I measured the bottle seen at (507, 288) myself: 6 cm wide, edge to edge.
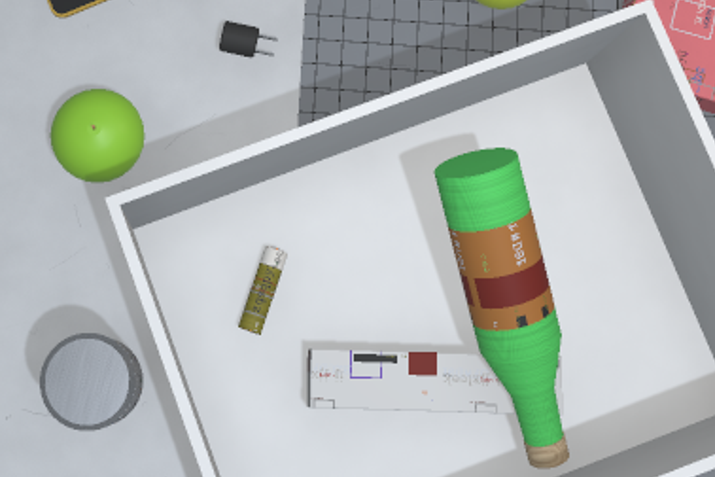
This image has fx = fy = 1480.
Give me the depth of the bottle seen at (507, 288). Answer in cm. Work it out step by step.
Real size ≈ 6.0 cm (given)
Edge pixels: (471, 319), (553, 299)
Size in pixels = sqrt((553 - 471)^2 + (319 - 299)^2) = 84 px
Depth = focal length * real size / size in pixels = 1480 * 6.0 / 84 = 105.7 cm
